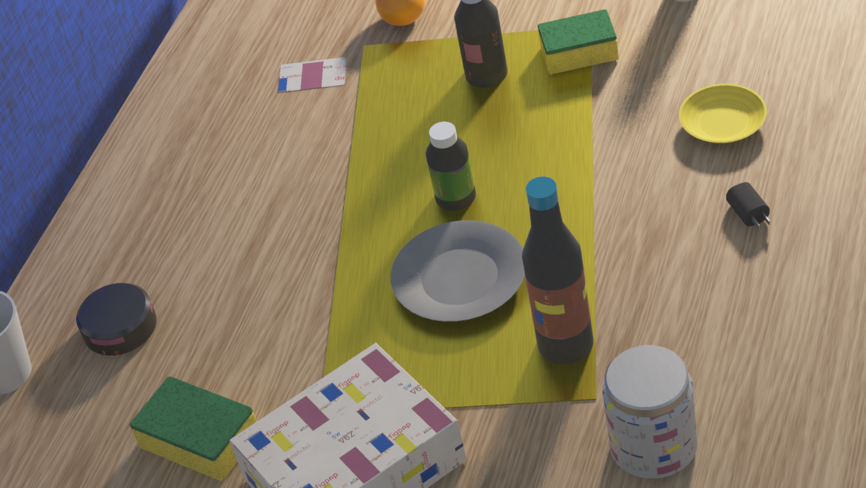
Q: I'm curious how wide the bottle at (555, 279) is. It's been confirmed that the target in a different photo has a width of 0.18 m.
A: The bottle at (555, 279) measures 0.06 m across.
